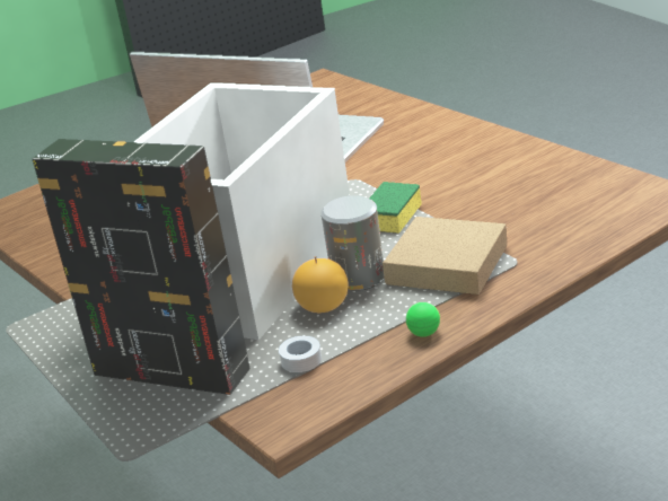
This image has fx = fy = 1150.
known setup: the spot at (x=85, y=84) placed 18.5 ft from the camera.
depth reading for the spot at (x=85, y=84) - 18.5 ft
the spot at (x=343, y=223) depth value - 6.1 ft
